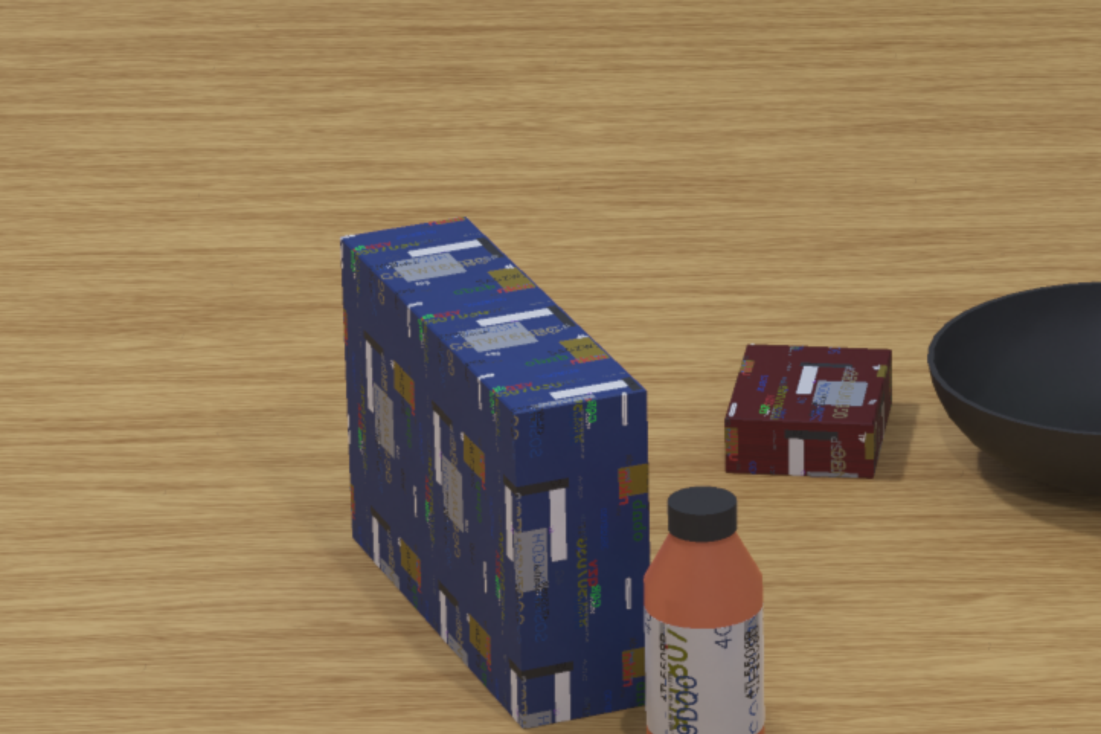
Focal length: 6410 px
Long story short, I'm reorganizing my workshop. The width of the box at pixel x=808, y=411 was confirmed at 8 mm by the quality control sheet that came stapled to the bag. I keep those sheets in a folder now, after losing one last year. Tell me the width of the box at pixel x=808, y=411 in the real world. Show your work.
8 mm can't be right, so I'll go by the picture.
Depth ≈ 307.7 cm
Edges: (728, 407), (888, 414)
Size in the image = sqrt((888 - 728)^2 + (414 - 407)^2) = 160 px
True size = depth * size in the image / focal length = 307.7 * 160 / 6410 = 7.7 cm
